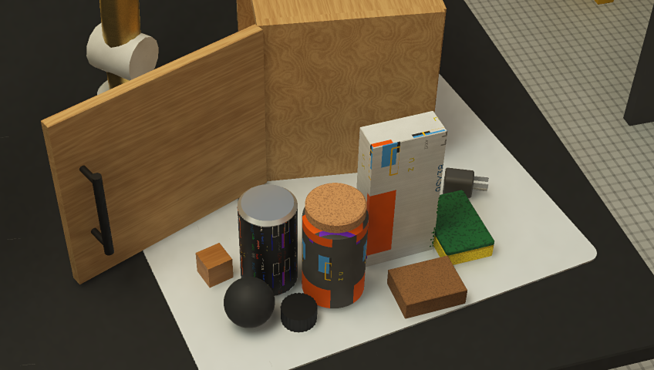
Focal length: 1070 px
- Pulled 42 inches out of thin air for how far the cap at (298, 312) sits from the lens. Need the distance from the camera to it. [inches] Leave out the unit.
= 46.7
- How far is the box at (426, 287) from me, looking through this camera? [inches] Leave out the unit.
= 47.7
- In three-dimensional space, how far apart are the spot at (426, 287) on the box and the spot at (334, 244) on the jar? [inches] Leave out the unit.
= 5.4
